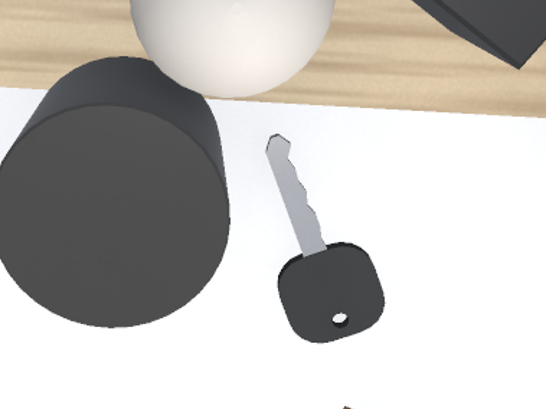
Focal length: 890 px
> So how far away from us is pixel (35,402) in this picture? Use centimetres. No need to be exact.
23 centimetres
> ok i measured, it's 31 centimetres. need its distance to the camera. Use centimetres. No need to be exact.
31 centimetres
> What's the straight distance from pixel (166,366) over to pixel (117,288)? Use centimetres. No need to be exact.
9 centimetres
